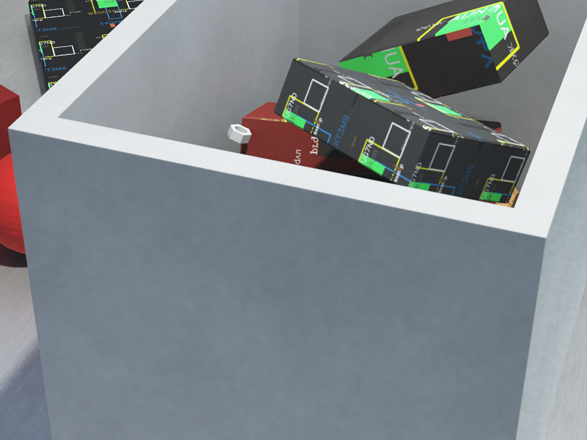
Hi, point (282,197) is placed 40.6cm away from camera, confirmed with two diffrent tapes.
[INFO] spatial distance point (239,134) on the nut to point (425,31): 9.8cm
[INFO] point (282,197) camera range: 40.6cm
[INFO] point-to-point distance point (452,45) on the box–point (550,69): 10.4cm
